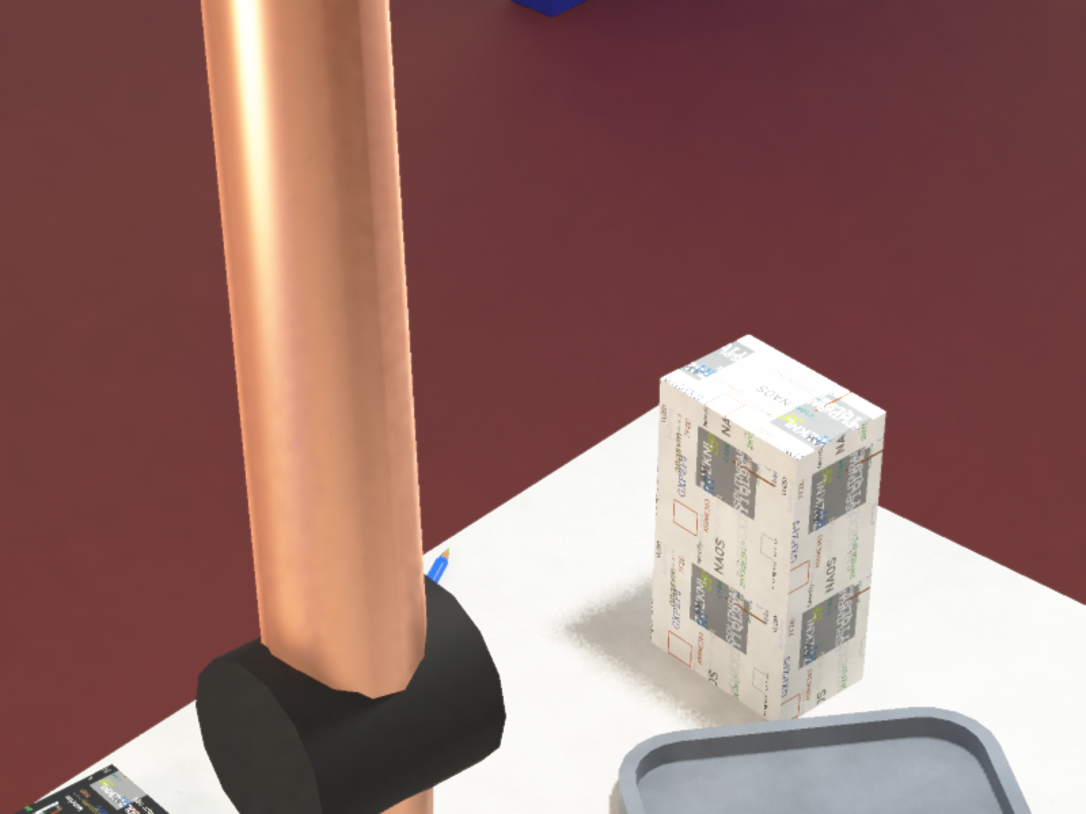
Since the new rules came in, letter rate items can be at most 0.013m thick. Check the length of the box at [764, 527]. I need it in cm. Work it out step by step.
Depth ~ 150.9 cm
Edges: (759, 713), (774, 349)
Apparent size = sqrt((774 - 759)**2 + (713 - 349)**2) = 364 px
Focal length ~ 3120 px
Real size = depth * apparent size / focal length = 150.9 * 364 / 3120 = 17.6 cm
